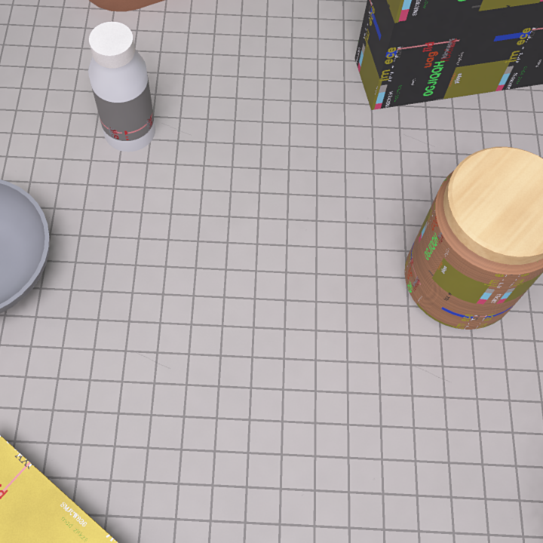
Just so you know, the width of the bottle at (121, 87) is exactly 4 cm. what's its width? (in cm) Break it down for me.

Actual span ≈ 4.0 cm (your figure)
So the width is 4.0 cm.
